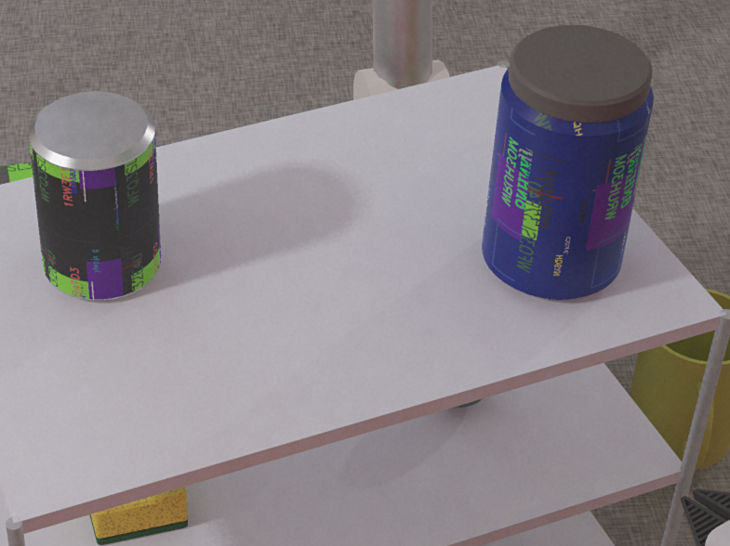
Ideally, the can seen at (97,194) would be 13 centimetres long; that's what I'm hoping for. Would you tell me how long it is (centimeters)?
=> ~12.6 centimetres
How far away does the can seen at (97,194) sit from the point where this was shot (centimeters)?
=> ~95.4 centimetres
